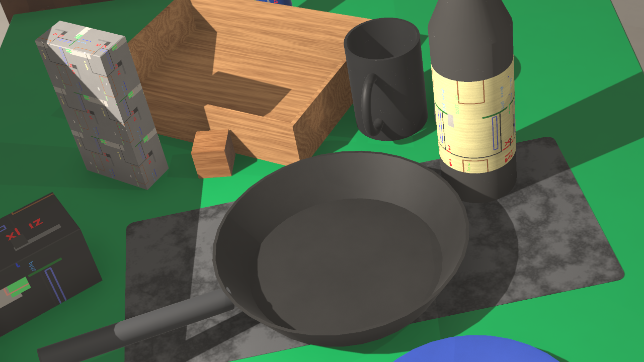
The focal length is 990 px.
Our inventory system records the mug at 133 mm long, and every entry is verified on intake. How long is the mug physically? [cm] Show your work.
Actual span = 13.3 cm (given)
So the length is 13.3 cm.
